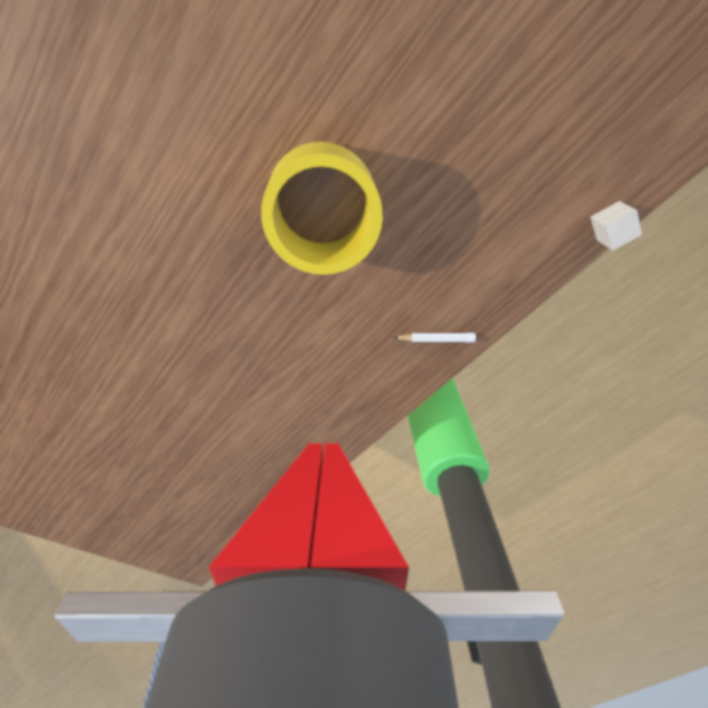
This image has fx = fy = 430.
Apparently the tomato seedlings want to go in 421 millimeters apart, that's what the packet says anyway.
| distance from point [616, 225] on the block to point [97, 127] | 430 millimeters. |
